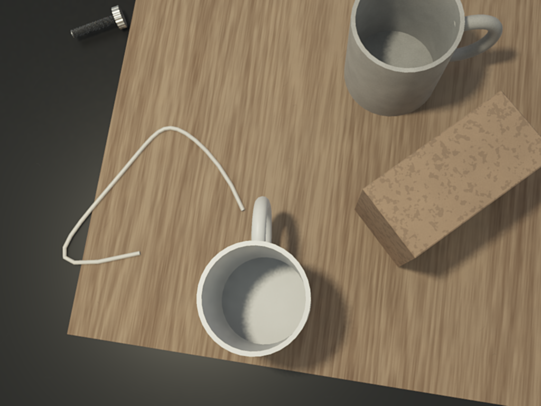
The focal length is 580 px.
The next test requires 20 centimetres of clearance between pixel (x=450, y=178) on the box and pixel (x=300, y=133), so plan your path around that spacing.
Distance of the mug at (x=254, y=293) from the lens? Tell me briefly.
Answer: 45.7 centimetres or so.
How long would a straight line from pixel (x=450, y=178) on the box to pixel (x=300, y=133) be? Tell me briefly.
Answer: Around 14.2 centimetres.
